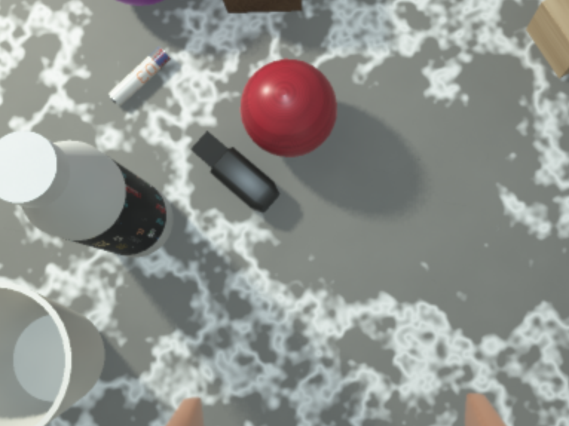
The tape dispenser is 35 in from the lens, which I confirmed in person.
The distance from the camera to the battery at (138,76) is 17 in.
